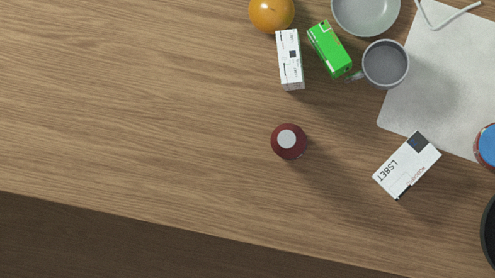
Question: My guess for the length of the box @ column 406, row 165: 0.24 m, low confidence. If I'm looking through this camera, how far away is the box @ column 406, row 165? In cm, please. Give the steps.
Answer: True size ≈ 11.2 cm
Opposite edges: (383, 189), (429, 142)
Size in the image = √((429 − 383)² + (189 − 142)²) = 66 px
Focal length ≈ 1950 px
Distance from the camera = focal length × true size ÷ size in the image = 1950 × 11.2 ÷ 66 = 330.9 cm
